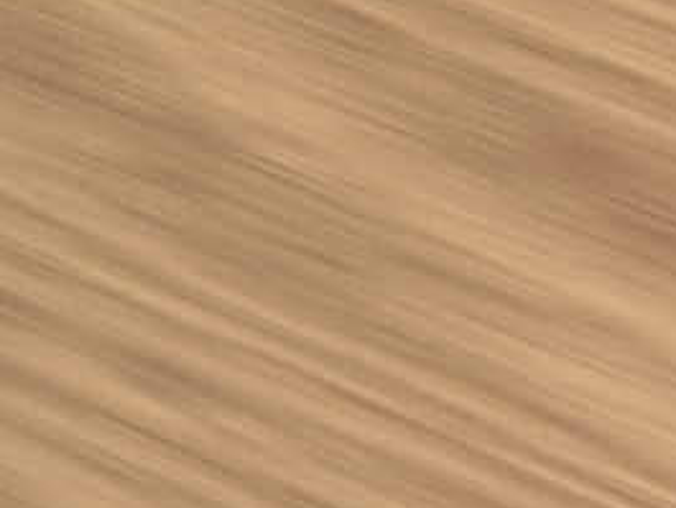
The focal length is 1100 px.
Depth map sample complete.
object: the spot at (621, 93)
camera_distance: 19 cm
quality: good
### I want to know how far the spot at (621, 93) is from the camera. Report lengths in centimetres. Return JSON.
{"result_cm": 19}

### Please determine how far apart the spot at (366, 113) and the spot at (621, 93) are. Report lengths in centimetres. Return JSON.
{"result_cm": 4.5}

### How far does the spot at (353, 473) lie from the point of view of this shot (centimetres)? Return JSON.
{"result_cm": 17.5}

